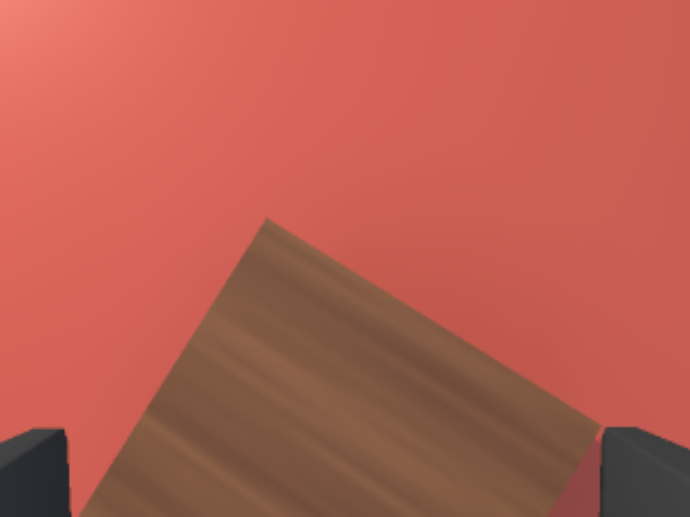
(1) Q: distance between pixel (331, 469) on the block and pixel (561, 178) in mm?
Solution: 92mm
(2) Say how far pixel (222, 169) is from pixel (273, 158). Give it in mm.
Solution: 12mm
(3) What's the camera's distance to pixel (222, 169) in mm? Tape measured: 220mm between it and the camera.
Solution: 220mm
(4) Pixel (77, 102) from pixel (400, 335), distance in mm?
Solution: 117mm
